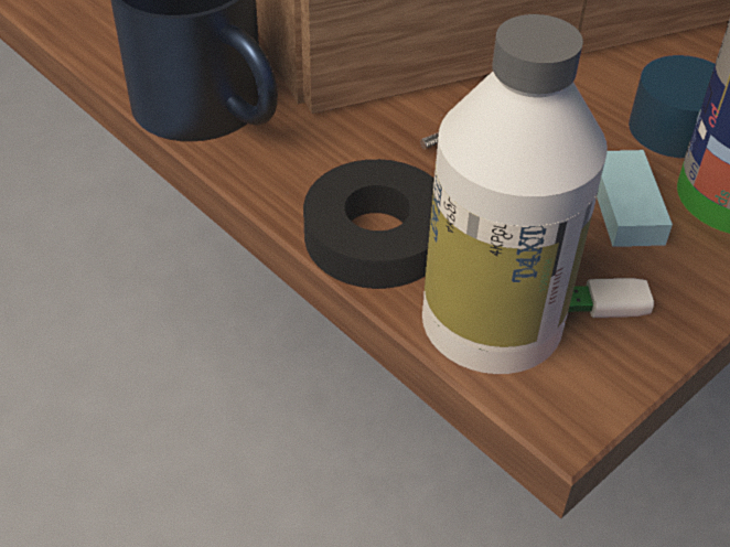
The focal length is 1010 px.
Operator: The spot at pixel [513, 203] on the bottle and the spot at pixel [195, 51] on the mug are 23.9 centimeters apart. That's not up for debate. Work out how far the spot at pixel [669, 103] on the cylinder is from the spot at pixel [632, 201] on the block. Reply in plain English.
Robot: 7.1 centimeters
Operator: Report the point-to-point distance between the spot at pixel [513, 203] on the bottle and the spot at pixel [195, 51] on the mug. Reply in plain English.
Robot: Straight line: 23.9 centimeters.
